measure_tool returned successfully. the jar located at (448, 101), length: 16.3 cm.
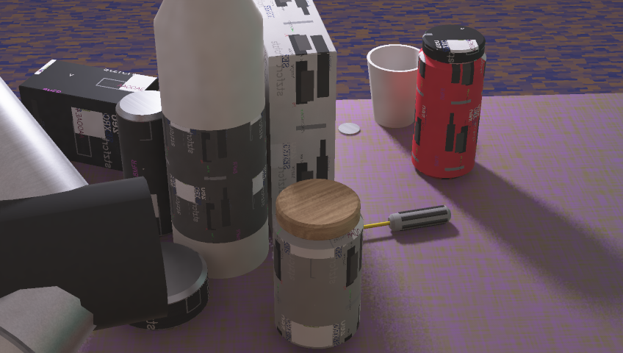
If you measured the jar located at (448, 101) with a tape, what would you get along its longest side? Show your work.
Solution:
Physical size = 16.3 cm (given)
There's nothing to calculate: the length is 16.3 cm.
